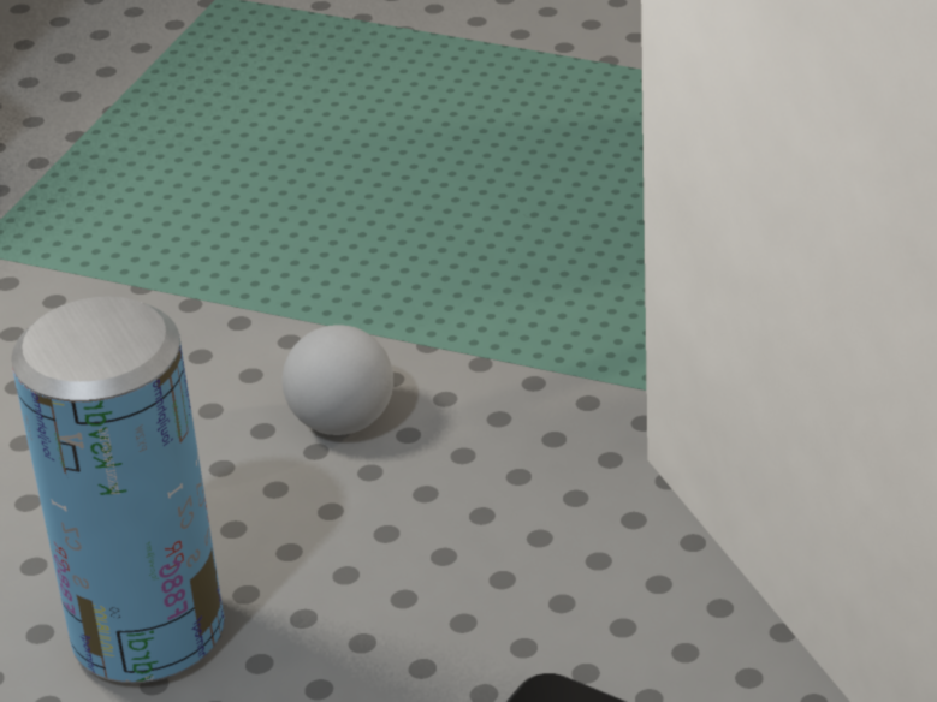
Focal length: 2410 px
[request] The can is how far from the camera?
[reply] roughly 78.1 centimetres
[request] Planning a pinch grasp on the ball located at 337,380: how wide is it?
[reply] roughly 4.1 centimetres
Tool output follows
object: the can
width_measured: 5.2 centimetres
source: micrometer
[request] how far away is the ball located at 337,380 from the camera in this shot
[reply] roughly 92.5 centimetres
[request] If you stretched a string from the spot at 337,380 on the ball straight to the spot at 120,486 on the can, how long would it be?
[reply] roughly 14.9 centimetres
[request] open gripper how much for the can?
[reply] 5.2 centimetres
